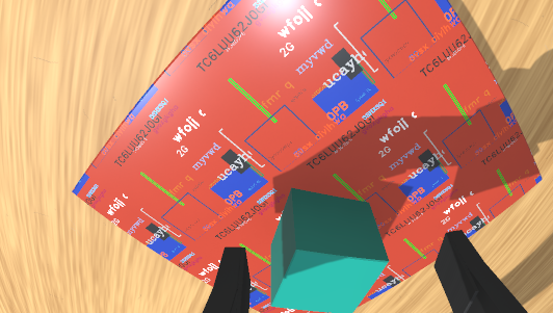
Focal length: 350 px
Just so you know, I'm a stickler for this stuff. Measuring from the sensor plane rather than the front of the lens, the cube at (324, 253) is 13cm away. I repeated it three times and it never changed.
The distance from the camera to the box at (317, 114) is 14cm.
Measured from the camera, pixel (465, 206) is 17cm away.
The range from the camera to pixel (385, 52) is 13cm.
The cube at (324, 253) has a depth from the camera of 13cm.
